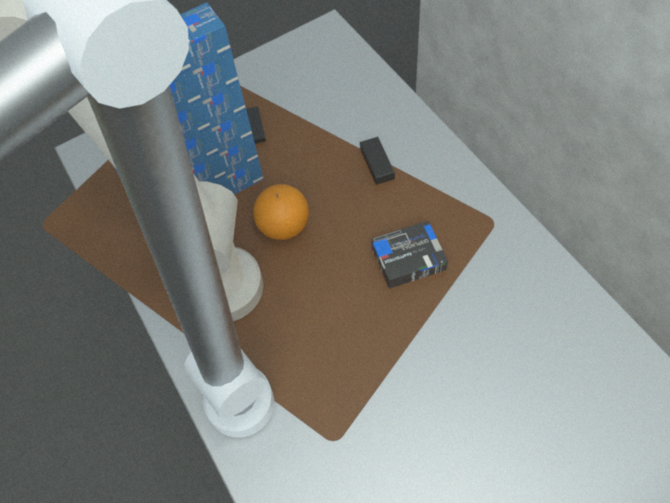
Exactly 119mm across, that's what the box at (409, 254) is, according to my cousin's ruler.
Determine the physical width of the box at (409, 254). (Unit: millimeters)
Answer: 119mm
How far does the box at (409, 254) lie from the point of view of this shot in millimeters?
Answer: 1294mm
